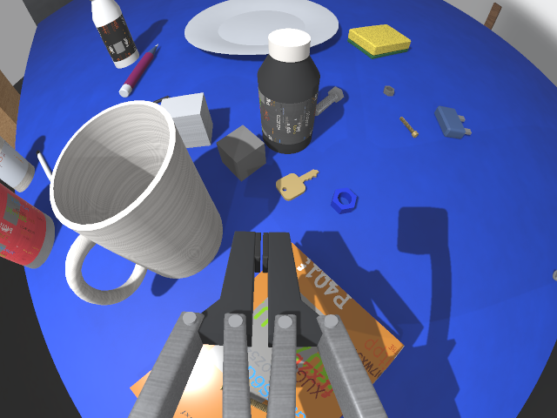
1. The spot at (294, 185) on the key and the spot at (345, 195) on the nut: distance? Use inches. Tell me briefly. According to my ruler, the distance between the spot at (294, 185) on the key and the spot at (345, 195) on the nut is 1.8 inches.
It comes to 1.8 inches.
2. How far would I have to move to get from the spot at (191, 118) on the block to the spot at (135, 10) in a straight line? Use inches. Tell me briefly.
22.4 inches
